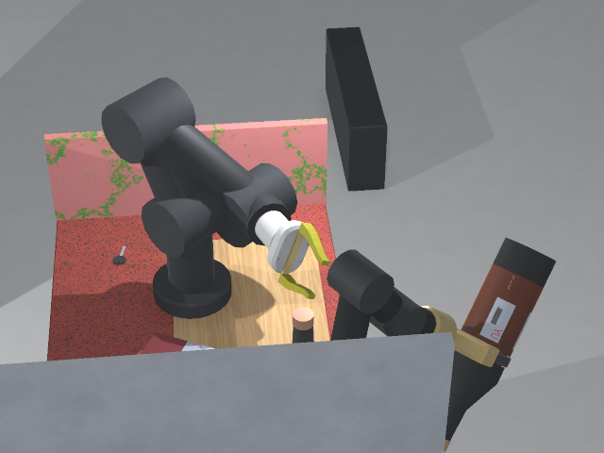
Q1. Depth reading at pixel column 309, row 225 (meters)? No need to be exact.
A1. 2 m

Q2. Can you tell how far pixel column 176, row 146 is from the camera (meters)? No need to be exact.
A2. 2.1 m

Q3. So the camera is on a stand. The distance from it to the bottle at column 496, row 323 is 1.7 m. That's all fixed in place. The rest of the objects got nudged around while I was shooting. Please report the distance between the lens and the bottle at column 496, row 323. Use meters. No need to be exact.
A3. 1.7 m

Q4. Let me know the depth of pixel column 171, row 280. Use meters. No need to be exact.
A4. 2.2 m

